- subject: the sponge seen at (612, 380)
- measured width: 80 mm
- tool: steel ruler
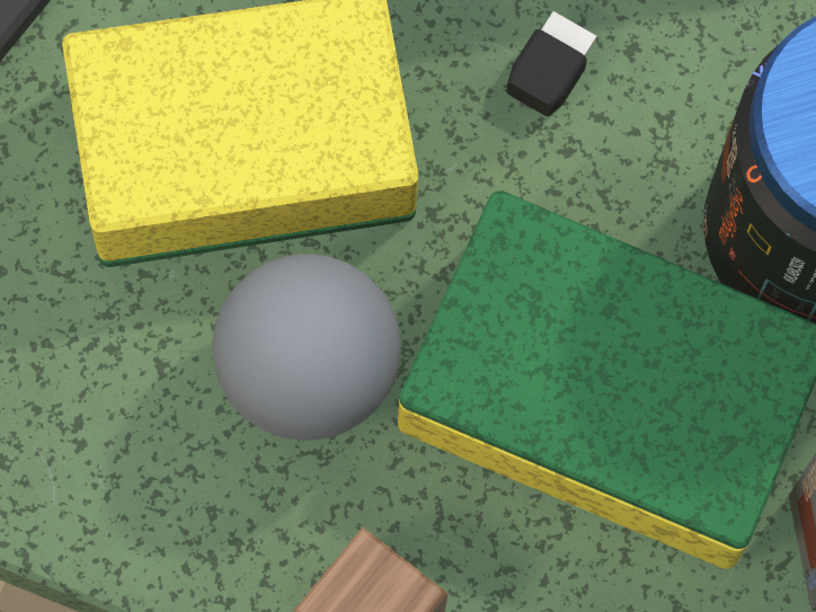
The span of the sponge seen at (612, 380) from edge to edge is 80 mm.
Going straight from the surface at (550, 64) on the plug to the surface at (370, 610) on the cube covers 190 mm.
